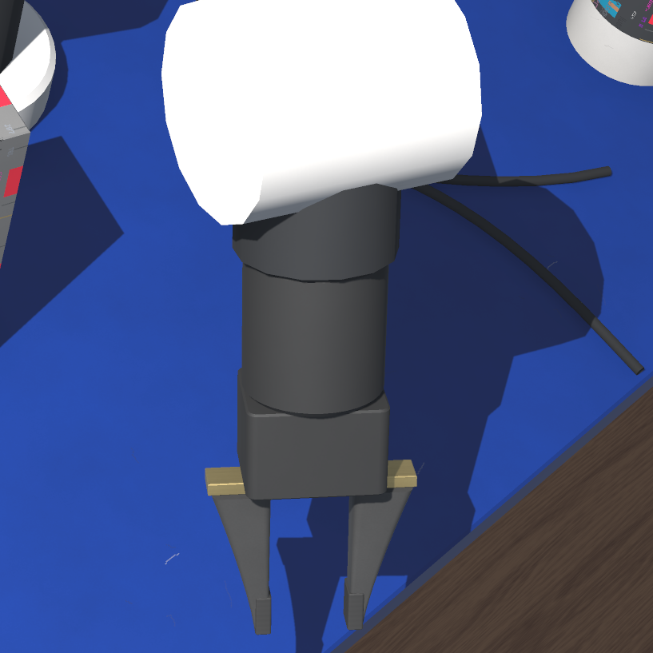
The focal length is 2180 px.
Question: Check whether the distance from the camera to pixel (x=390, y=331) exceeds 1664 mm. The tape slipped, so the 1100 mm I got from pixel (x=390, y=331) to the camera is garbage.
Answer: no

